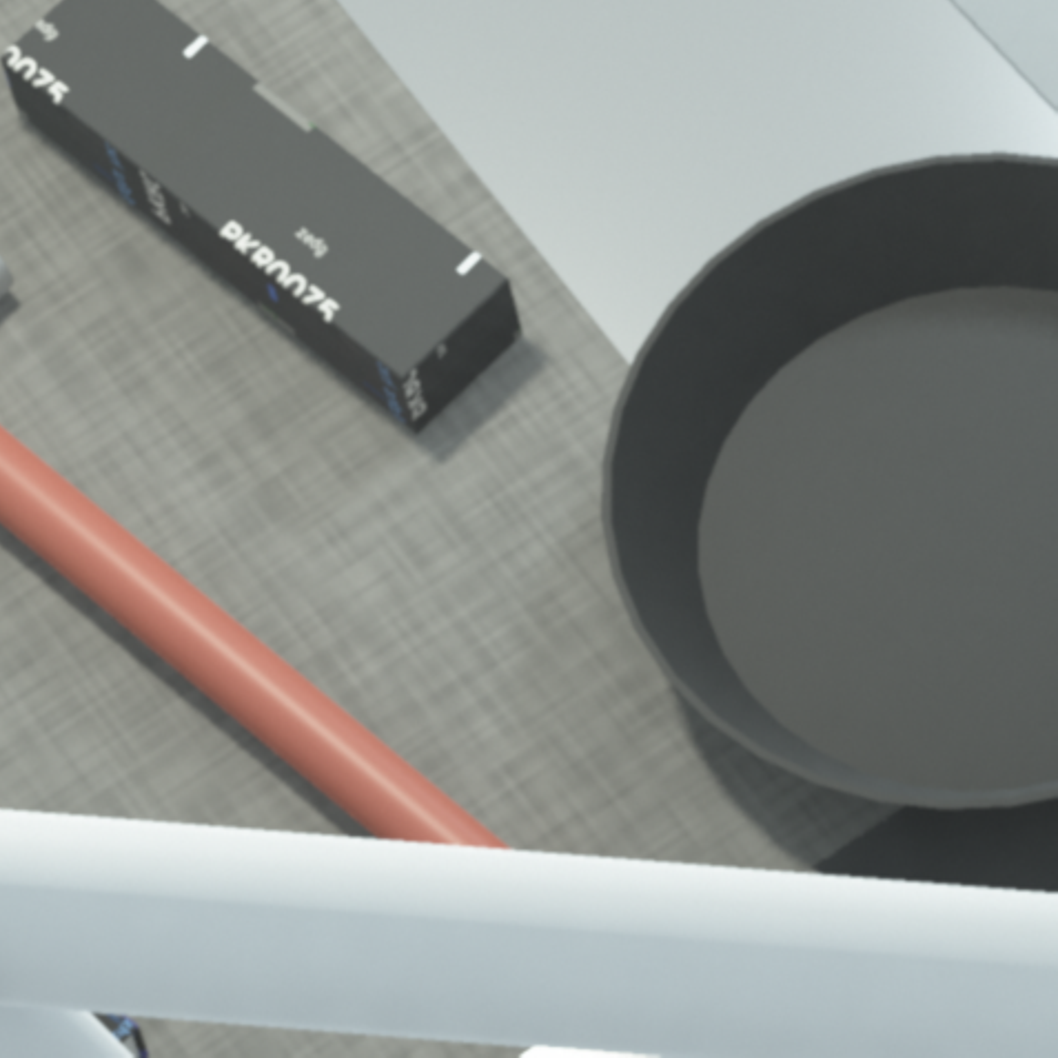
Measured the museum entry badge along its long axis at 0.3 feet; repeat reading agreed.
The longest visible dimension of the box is 0.6 feet.
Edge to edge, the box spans 0.2 feet.
